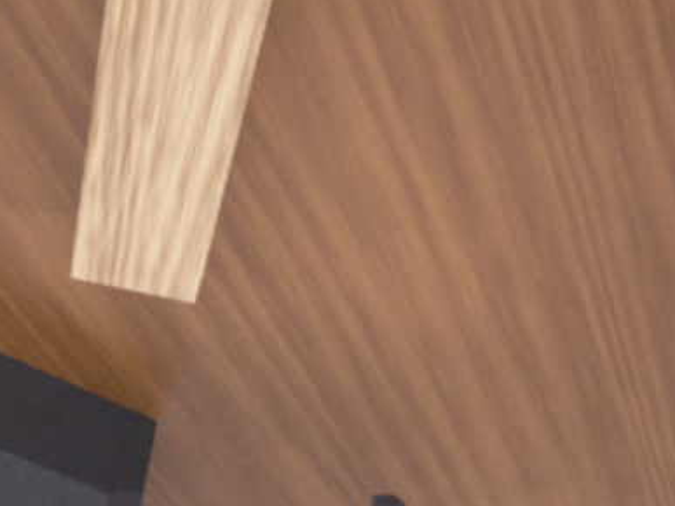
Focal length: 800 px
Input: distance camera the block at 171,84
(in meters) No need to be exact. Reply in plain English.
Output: Estimated at 0.18 m.
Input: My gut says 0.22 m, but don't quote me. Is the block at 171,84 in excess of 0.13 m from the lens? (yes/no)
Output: Yes
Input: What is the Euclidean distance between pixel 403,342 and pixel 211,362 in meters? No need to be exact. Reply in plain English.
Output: Straight line: 0.07 m.
